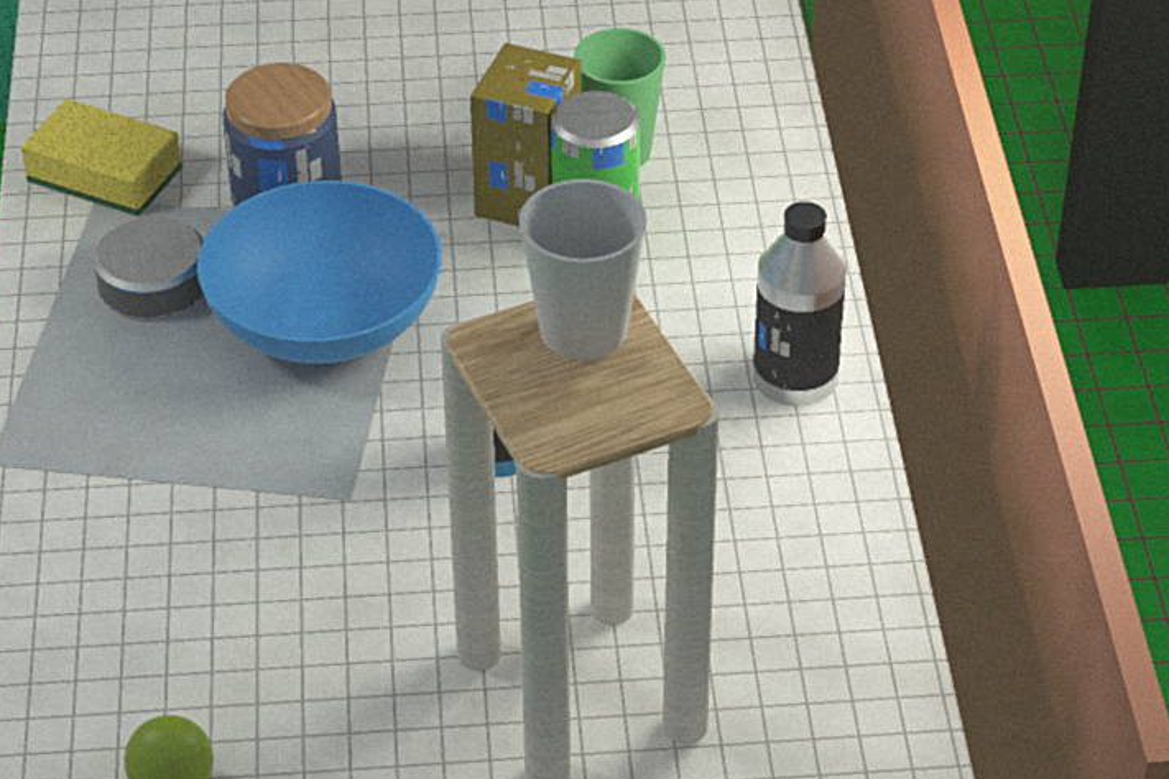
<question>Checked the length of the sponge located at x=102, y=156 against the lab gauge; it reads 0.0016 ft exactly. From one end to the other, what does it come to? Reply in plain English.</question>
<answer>It looks closer to 0.4 ft, so I'd double-check that 0.0016 ft.</answer>
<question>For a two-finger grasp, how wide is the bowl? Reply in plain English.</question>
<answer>Around 0.6 ft, I'd say.</answer>
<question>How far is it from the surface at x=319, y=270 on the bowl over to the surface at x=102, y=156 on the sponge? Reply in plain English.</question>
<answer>They're about 0.7 ft apart.</answer>
